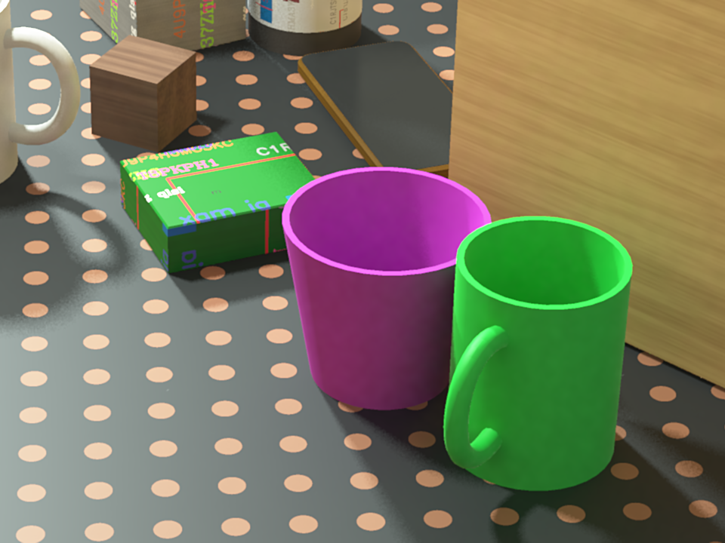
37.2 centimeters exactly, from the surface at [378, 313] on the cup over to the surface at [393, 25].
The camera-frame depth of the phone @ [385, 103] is 125.5 centimeters.
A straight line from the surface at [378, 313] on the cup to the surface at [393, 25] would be 37.2 centimeters long.
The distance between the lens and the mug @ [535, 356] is 96.5 centimeters.
